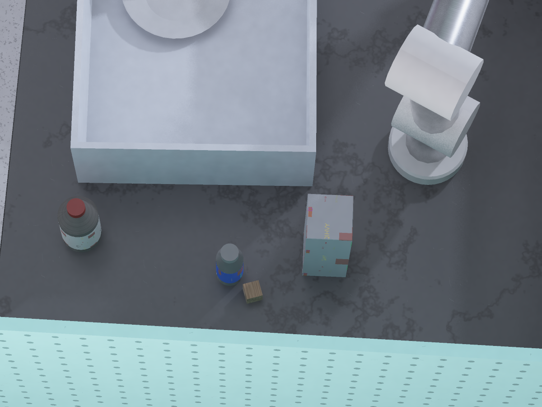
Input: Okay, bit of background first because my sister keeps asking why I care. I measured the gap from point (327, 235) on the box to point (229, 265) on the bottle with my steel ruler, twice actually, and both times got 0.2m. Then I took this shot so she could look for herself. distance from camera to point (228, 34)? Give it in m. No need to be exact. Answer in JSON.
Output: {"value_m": 3.7}
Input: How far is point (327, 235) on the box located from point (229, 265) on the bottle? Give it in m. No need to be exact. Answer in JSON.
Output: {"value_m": 0.2}
